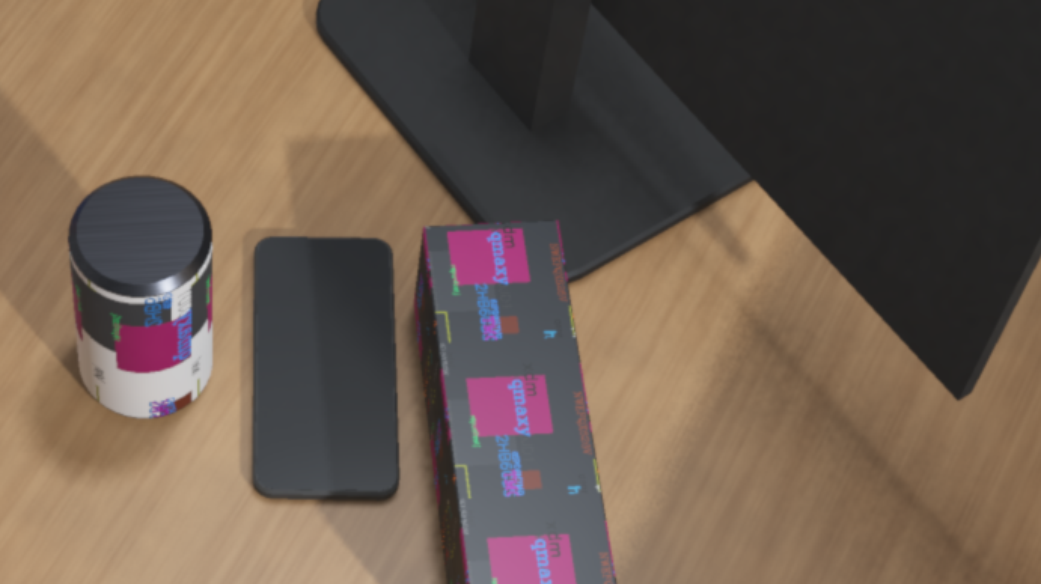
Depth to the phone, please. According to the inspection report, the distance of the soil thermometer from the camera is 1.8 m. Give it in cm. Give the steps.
Physical size: about 6.9 cm
Edge pixels: (253, 368), (395, 368)
Size in the image = 395 - 253 = 142 px
Focal length: about 2480 px
Depth = focal length * physical size / size in the image = 2480 * 6.9 / 142 = 120.5 cm
